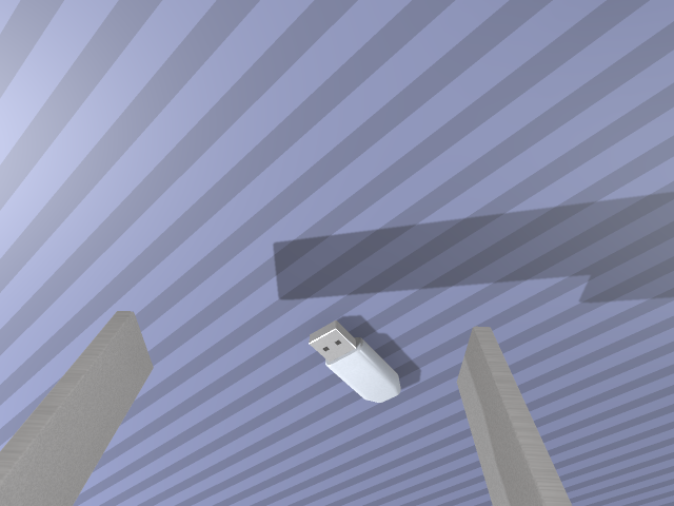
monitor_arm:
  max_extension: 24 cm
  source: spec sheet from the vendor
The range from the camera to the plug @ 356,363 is 13 cm.
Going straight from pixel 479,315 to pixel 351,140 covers 8 cm.
